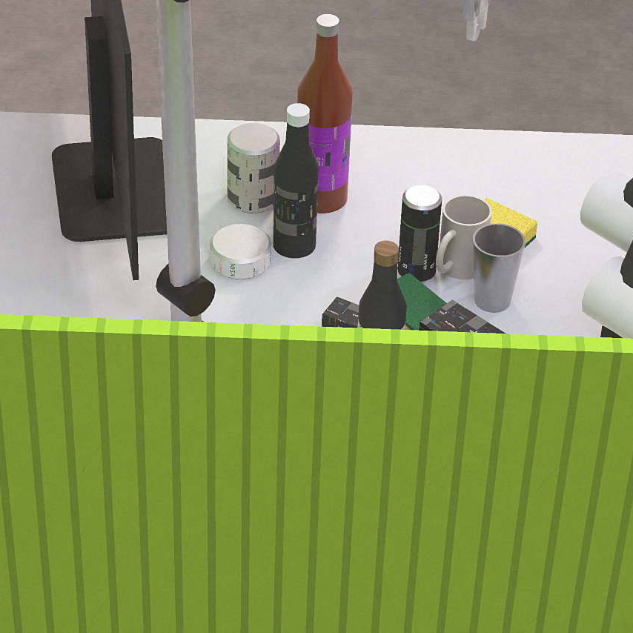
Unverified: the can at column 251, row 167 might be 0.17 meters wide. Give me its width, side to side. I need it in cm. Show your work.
Distance ≈ 299.3 cm
Edge pixels: (227, 168), (273, 168)
Span in the image = 273 − 227 = 46 px
Focal length ≈ 2140 px
True span = distance × span in the image ÷ focal length = 299.3 × 46 ÷ 2140 = 6.4 cm
